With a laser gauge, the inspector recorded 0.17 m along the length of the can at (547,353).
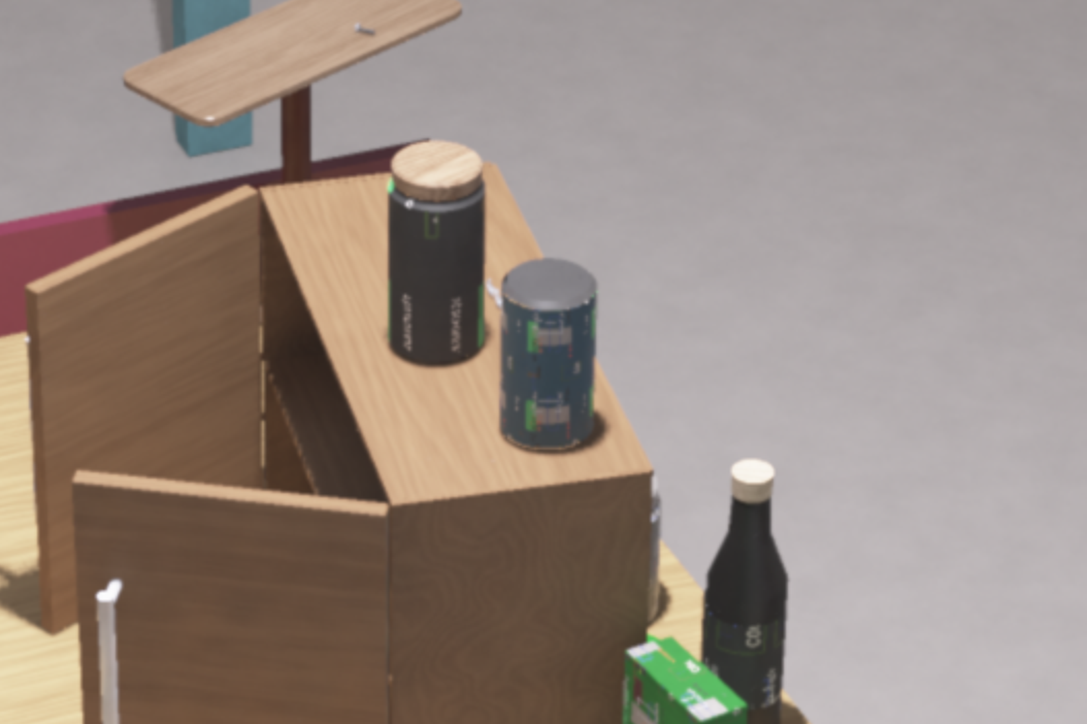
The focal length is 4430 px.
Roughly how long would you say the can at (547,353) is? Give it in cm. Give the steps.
True span ≈ 17.0 cm (given)
So the length is 17.0 cm.
